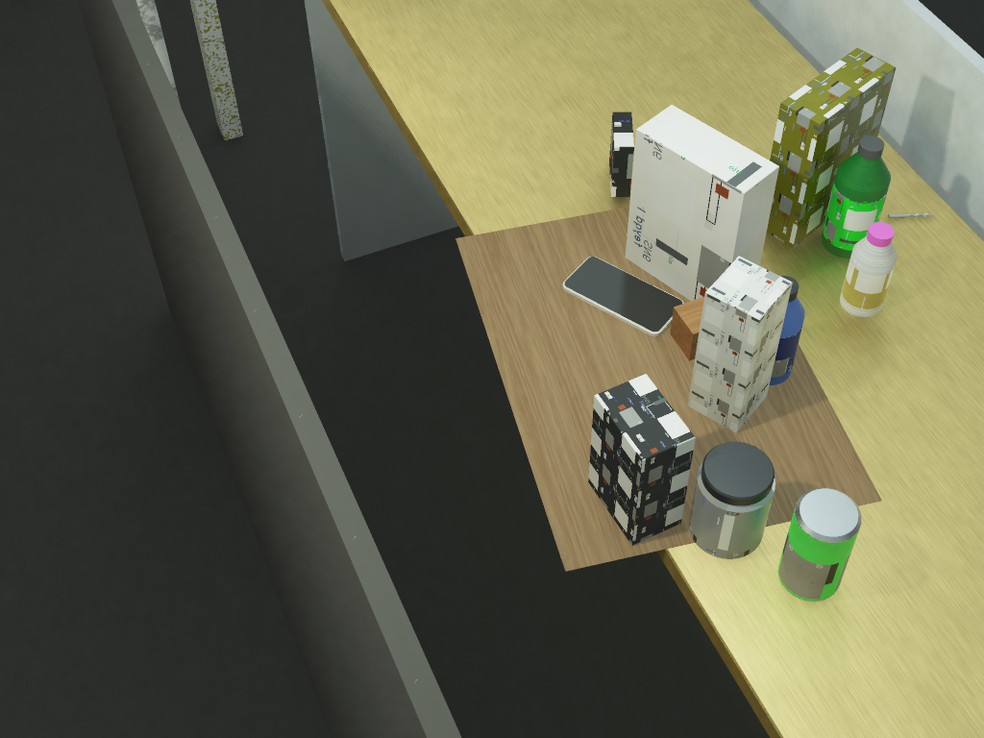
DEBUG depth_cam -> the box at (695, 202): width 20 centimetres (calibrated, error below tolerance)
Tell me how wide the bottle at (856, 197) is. 7 centimetres
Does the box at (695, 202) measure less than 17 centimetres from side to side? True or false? false
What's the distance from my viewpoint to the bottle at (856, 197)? 187 centimetres
